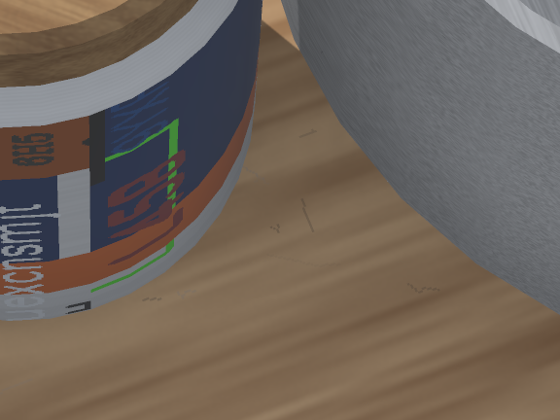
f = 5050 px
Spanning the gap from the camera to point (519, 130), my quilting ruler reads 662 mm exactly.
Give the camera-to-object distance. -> That's given as 662 mm.
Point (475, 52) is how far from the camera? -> The depth is 649 mm.
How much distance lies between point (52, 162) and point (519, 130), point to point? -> I get 62 mm.
